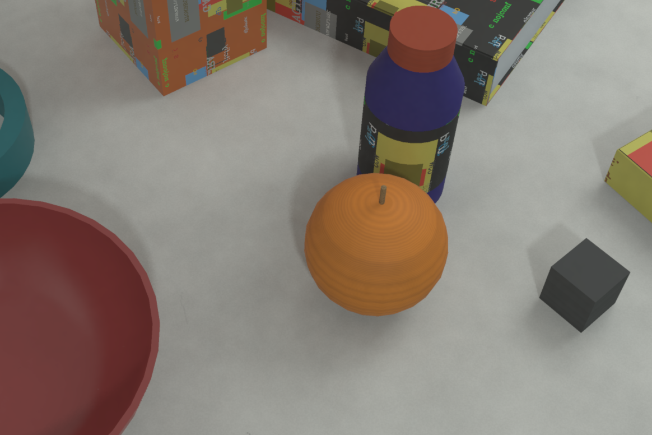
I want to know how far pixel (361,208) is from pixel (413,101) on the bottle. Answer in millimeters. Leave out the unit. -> 56
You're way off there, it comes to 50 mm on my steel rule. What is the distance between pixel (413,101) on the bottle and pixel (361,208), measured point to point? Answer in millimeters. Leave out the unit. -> 50
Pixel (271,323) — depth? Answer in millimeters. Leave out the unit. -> 399
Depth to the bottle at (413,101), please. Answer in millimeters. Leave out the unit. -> 385
